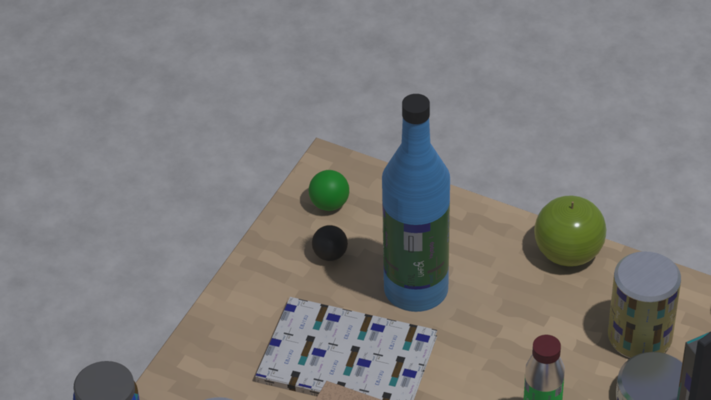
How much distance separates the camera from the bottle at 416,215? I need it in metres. 2.23 m
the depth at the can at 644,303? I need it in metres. 2.22 m
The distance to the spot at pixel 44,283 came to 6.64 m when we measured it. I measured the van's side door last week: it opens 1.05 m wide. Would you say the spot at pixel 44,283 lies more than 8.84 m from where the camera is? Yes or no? no
